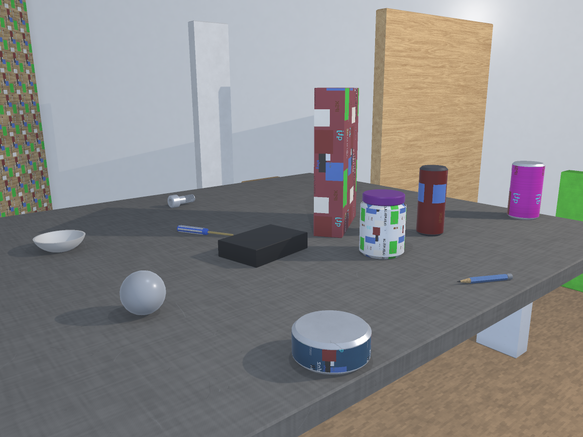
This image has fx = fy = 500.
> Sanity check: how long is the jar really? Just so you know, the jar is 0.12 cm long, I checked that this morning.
That 0.12 cm doesn't fit this picture. I'd estimate 0.12 m.
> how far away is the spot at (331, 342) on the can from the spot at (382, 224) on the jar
about 0.36 m
